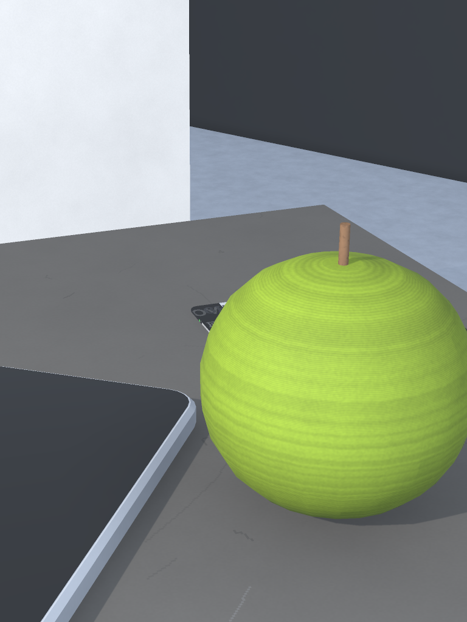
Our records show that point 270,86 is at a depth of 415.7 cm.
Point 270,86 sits 415.7 cm from the camera.
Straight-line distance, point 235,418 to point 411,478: 4.3 cm.
